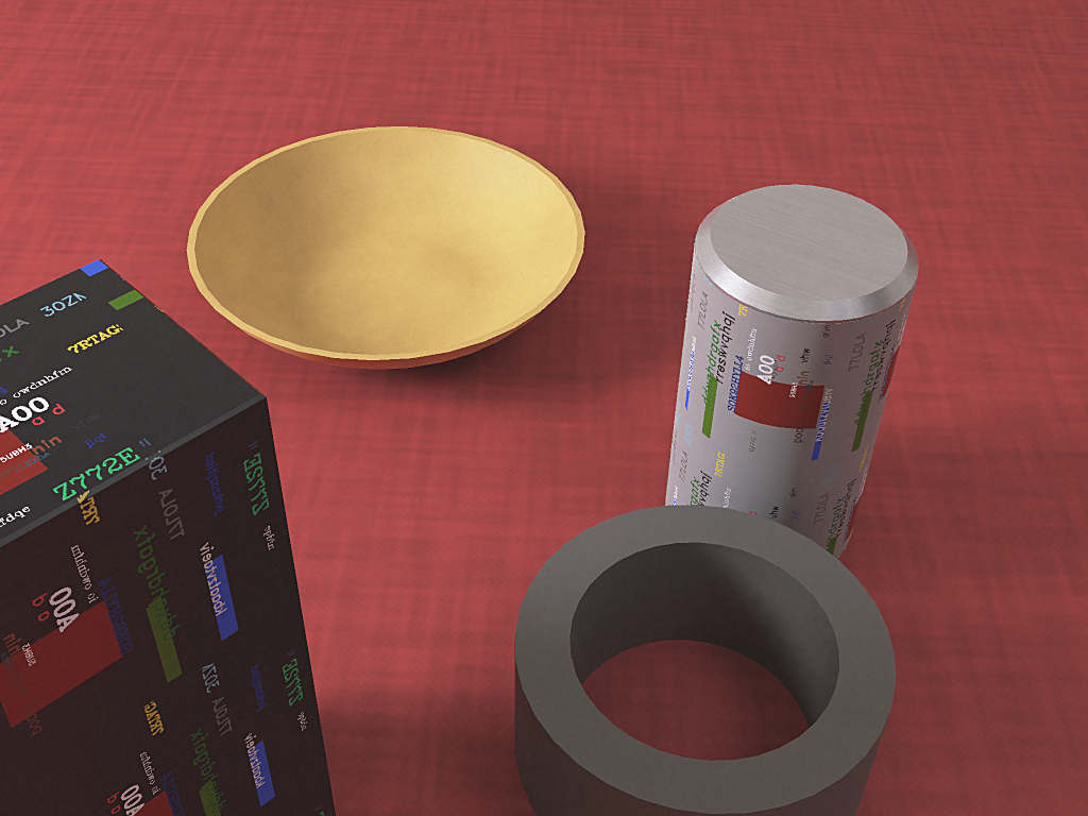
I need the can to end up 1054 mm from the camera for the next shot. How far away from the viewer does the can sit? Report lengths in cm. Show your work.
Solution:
Real size ≈ 6.4 cm
Opposite edges: (684, 335), (888, 387)
Size in the image = sqrt((888 - 684)^2 + (387 - 335)^2) = 211 px
Focal length ≈ 1360 px
Distance = focal length * real size / size in the image = 1360 * 6.4 / 211 = 41.3 cm
